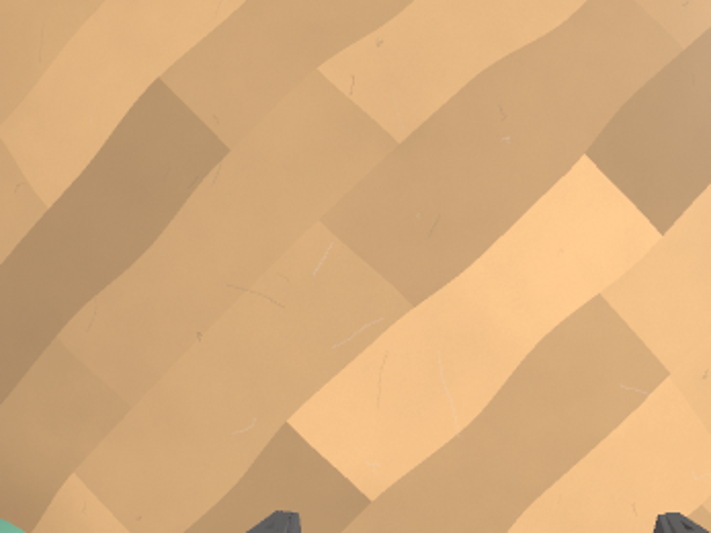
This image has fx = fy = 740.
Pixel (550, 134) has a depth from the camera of 22.4 centimeters.
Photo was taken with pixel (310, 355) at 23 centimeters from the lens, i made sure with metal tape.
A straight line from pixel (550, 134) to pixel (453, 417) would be 9.4 centimeters long.
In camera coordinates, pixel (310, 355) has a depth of 23 centimeters.
